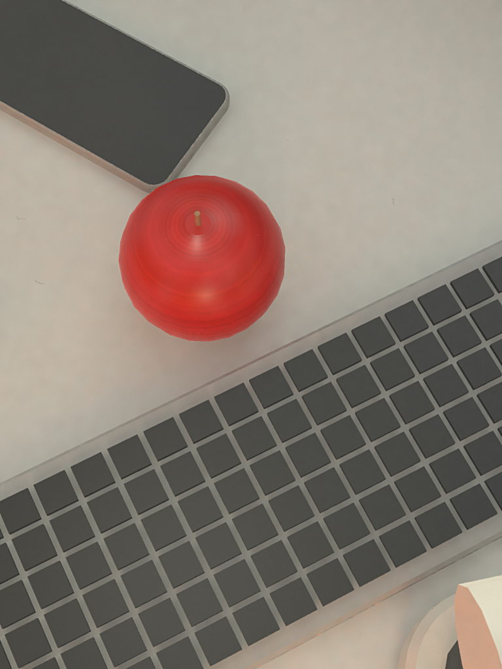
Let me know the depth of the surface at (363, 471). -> Roughly 49.8 cm from the viewpoint.
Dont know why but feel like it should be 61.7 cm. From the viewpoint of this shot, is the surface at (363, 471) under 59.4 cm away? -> Yes.
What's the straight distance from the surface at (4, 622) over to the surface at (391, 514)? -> Somewhere around 18.2 cm.
